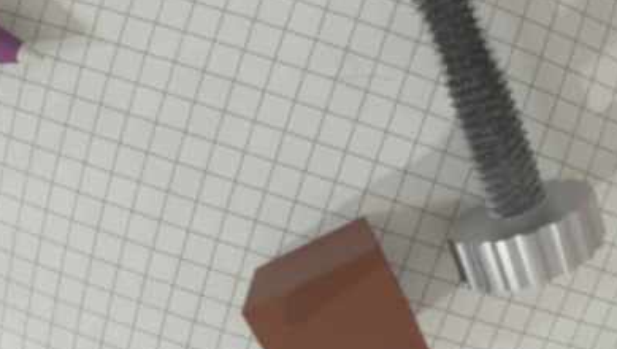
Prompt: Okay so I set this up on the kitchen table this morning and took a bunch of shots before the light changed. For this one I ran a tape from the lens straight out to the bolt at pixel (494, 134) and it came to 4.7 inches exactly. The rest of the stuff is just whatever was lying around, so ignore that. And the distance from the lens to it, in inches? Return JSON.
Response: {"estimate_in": 4.7}

